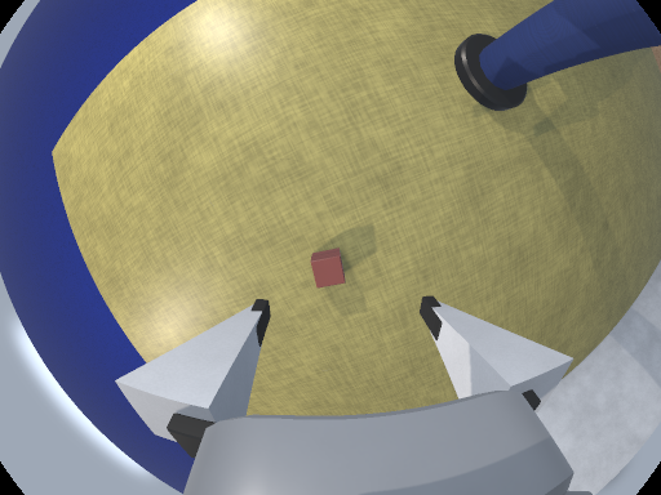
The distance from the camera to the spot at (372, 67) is 185 mm.
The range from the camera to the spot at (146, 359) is 279 mm.
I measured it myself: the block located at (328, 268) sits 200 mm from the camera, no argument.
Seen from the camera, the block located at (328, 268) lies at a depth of 200 mm.
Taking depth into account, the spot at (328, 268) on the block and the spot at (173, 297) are 185 mm apart.
